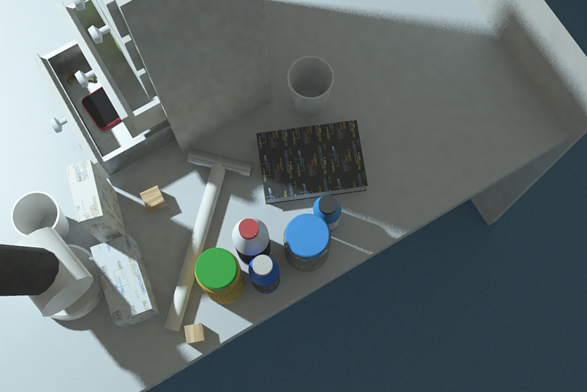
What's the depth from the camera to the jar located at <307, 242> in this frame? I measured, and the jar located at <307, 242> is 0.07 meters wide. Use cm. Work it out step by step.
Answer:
Real size = 7.0 cm (from the question)
Opposite edges: (283, 242), (330, 242)
Size in pixels = 330 − 283 = 47 px
Focal length ≈ 800 px
Depth = focal length × real size / size in pixels = 800 × 7.0 / 47 = 119.1 cm
